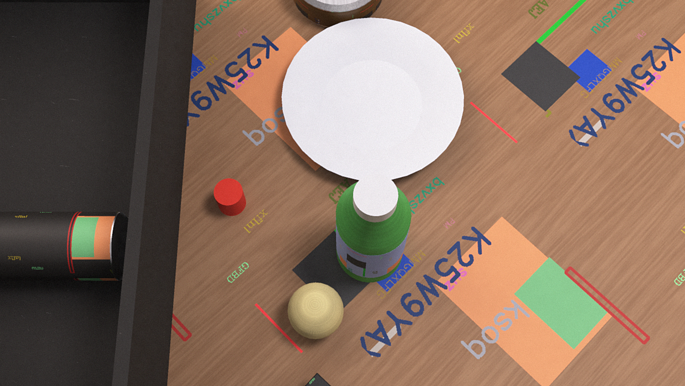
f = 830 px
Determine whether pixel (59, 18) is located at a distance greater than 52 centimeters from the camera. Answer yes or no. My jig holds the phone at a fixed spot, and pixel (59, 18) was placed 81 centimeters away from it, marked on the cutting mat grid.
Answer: Yes
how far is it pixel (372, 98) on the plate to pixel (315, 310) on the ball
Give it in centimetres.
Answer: 22.1
